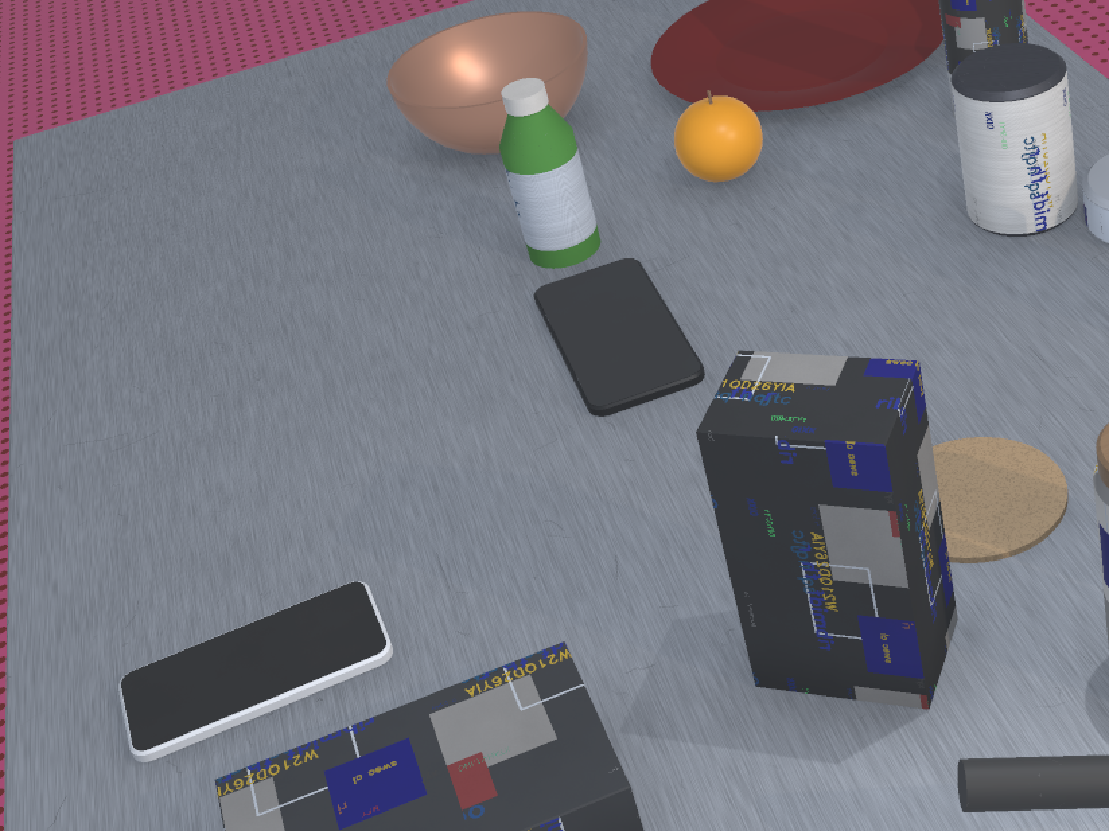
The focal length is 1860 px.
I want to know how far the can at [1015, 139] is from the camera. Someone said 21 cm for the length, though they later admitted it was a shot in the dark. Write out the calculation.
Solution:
Physical size ≈ 12.5 cm
Edges: (1006, 45), (1023, 235)
Size in pixels = √((1023 - 1006)² + (235 - 45)²) = 191 px
Distance = focal length · physical size / size in pixels = 1860 · 12.5 / 191 = 121.7 cm
